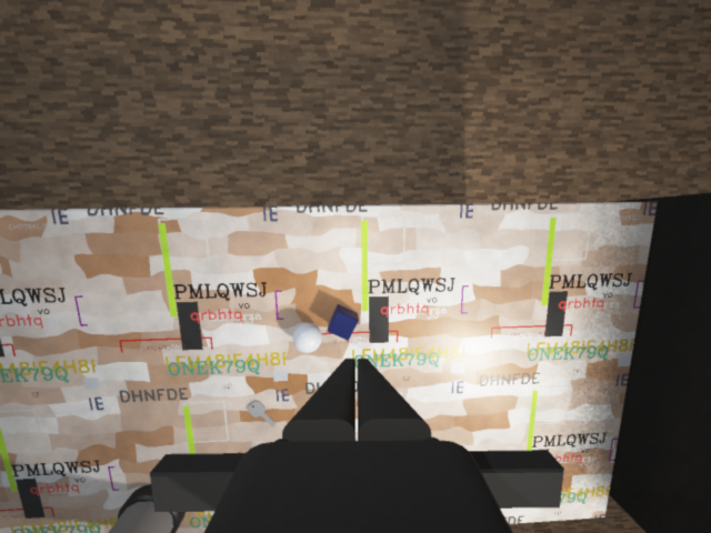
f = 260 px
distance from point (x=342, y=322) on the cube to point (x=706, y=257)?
51.6 cm
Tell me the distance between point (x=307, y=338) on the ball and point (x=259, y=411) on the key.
15.8 cm
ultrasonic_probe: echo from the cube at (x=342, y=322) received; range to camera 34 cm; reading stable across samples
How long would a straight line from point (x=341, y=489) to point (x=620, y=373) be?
57.5 cm
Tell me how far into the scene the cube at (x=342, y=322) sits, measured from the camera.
34 cm
